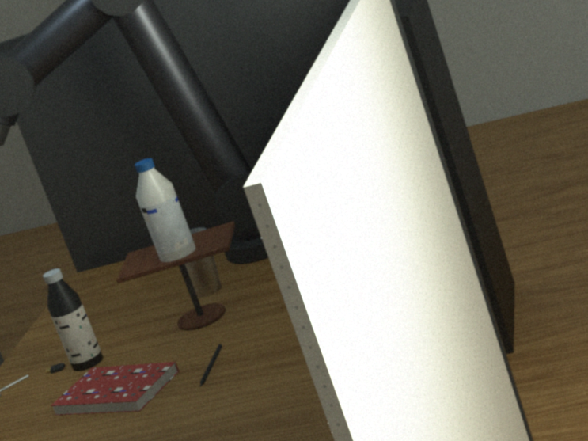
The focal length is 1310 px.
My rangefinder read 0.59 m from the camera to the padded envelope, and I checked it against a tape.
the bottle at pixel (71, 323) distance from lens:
2.17 m.
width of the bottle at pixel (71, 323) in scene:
0.05 m.
